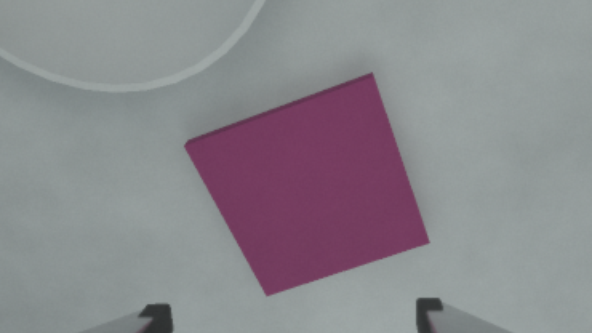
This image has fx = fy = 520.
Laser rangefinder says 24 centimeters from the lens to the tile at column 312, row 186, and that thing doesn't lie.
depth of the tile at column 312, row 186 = 24 centimeters
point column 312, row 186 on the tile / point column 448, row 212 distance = 7 centimeters
